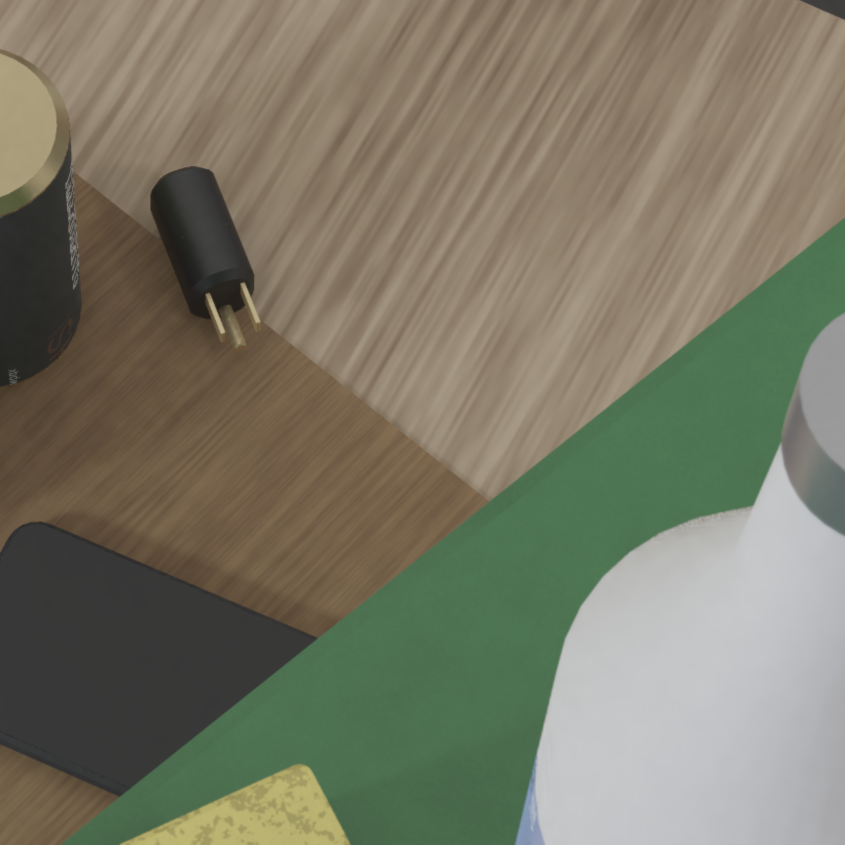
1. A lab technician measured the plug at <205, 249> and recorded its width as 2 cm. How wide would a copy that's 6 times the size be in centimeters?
12
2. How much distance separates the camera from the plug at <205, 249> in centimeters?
92.7
